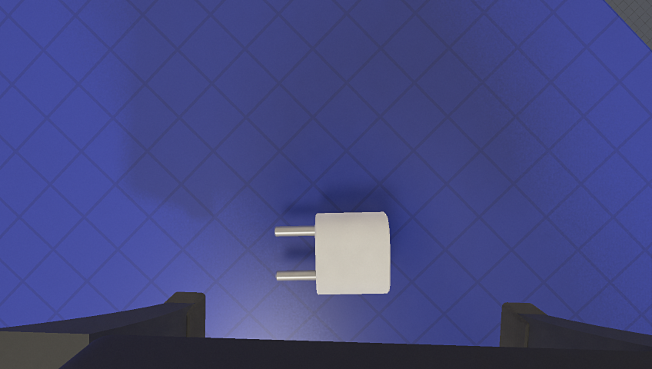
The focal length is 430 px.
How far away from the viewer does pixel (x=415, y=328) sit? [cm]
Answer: 19.4 centimetres
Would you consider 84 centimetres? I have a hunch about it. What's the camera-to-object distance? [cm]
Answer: 19.4 centimetres
